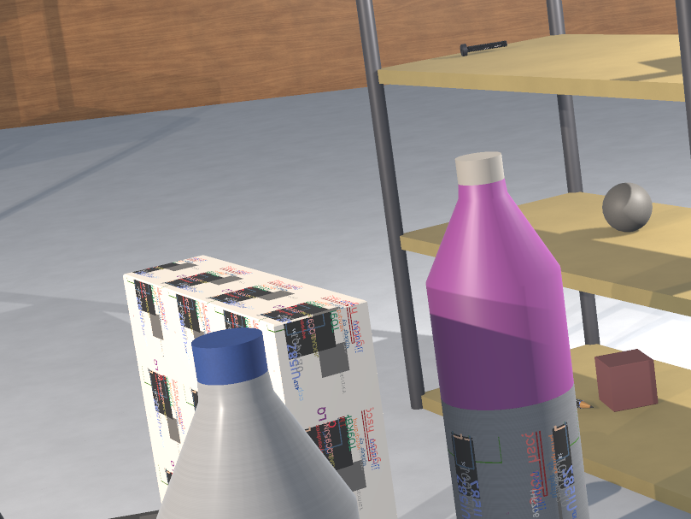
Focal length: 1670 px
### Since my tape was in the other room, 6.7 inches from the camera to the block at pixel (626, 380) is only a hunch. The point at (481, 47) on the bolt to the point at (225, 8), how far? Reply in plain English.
Straight-line distance, the point at (481, 47) on the bolt to the point at (225, 8): 117.6 inches.

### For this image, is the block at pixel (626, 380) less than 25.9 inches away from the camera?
No.

